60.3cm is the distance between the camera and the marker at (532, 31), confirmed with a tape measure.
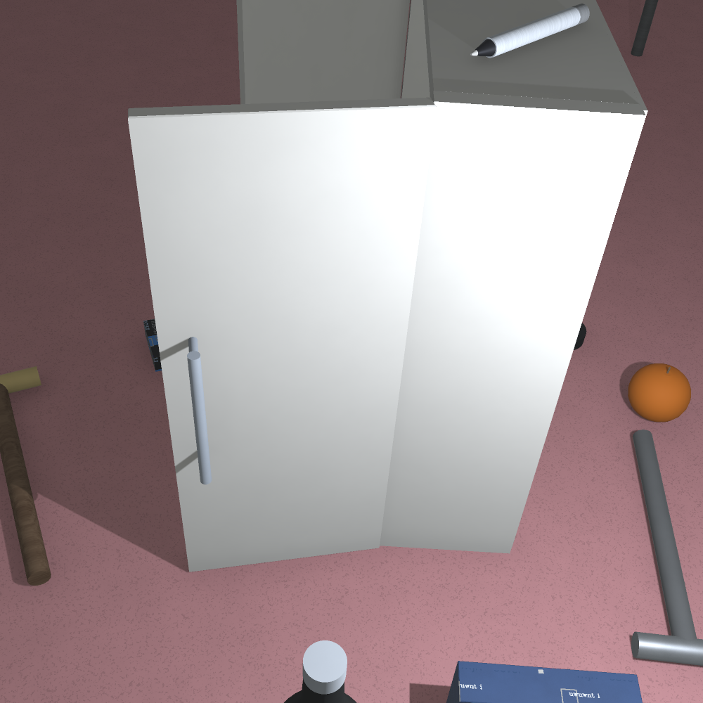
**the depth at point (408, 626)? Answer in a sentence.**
Point (408, 626) has a depth from the camera of 80.1cm.

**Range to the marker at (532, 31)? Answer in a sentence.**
Relative to the camera, the marker at (532, 31) sits at a depth of 60.3cm.

